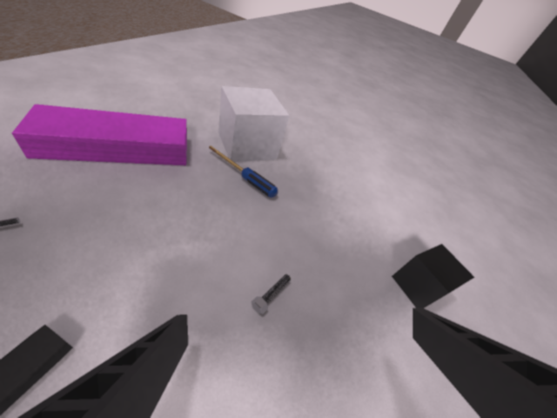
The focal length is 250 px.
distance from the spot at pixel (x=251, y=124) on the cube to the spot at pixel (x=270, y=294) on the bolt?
15.1 cm
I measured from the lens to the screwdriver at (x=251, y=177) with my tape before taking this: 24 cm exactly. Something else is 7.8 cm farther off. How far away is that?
31.8 cm
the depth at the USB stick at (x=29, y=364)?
11.9 cm
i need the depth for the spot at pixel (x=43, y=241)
16.7 cm
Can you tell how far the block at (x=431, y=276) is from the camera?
18.3 cm
